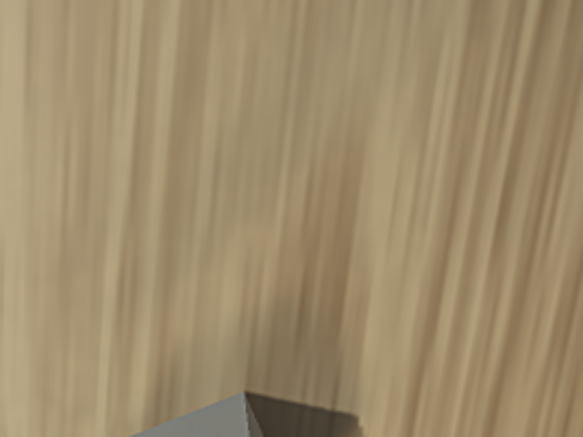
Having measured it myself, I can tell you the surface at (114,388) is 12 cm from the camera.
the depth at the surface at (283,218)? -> 12 cm.
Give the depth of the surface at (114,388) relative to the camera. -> 12 cm.
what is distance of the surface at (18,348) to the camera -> 12 cm.
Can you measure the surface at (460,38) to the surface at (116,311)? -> 6 cm.
